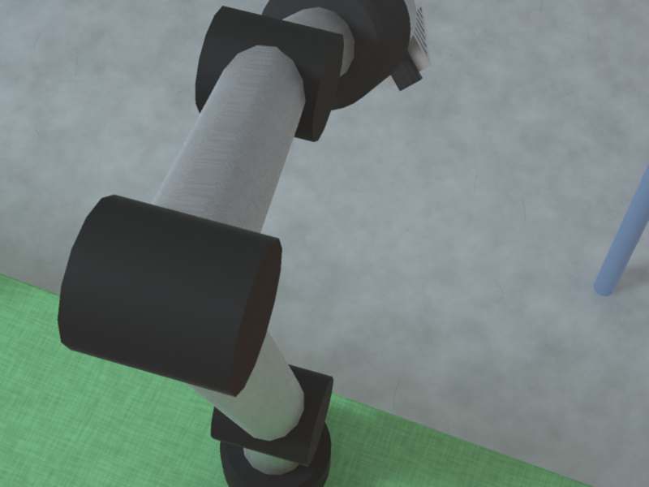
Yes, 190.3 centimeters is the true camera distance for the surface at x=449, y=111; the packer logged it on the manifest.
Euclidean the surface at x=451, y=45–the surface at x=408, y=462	124.9 centimeters
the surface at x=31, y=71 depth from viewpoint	193.3 centimeters
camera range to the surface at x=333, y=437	84 centimeters
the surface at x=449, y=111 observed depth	190.3 centimeters
